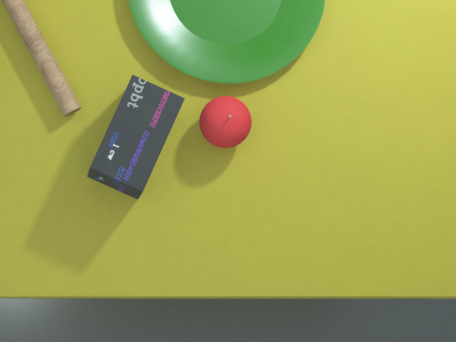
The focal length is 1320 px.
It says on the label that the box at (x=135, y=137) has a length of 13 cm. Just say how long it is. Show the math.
Real size = 13.0 cm (your figure)
No estimate is needed, so the answer is 13.0 cm.
